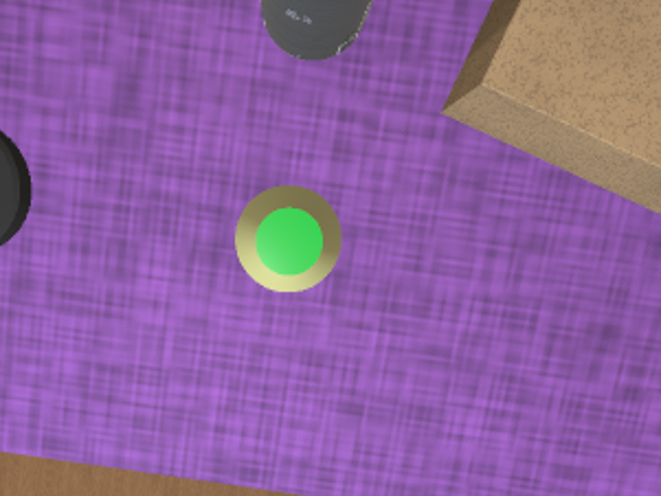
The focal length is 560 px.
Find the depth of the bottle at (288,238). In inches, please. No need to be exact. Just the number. 10
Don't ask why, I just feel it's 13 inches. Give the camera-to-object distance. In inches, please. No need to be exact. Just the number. 10
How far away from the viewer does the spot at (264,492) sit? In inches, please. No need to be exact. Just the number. 47
